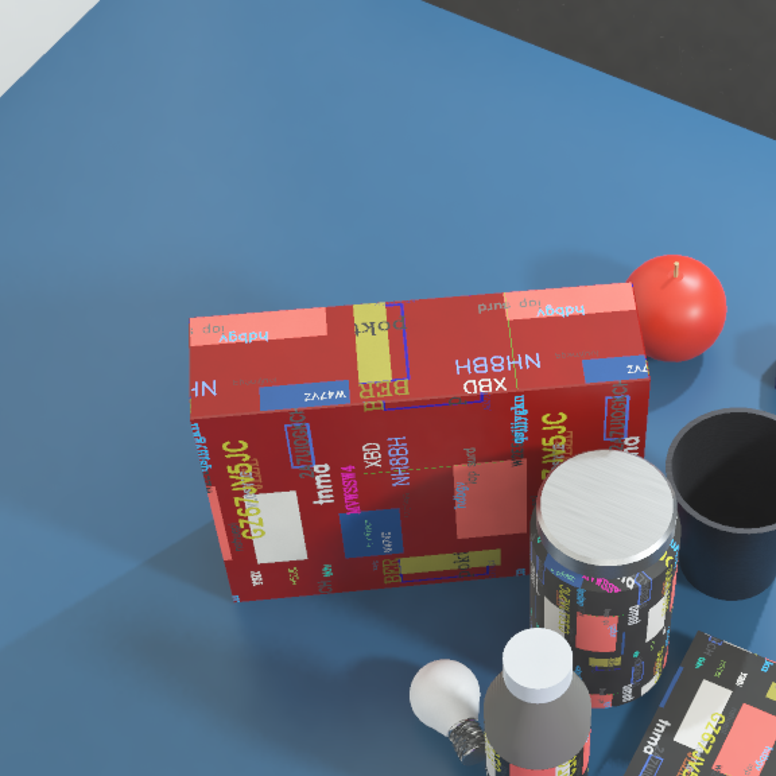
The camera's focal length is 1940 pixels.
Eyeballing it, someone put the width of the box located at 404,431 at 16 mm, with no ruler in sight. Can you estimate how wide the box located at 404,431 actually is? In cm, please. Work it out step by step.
Depth: about 91.6 cm
Endpoints: (200, 461), (646, 424)
Size in pixels = sqrt((646 - 200)^2 + (461 - 424)^2) = 448 px
True size = depth * size in pixels / focal length = 91.6 * 448 / 1940 = 21.2 cm
